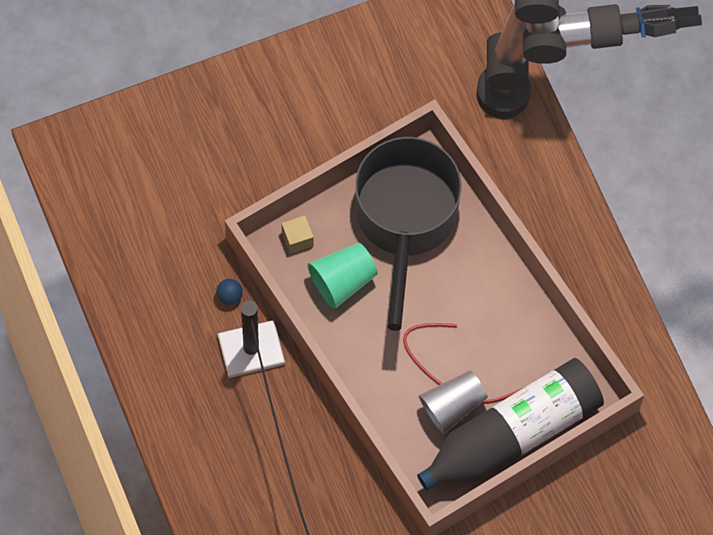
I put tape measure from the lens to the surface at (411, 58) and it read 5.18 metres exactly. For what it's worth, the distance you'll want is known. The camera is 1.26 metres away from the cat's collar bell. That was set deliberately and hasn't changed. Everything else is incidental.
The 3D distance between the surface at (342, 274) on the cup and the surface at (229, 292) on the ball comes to 0.19 metres.
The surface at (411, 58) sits 5.18 metres from the camera.
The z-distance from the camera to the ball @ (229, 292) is 4.98 metres.
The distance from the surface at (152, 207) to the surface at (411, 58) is 0.51 metres.
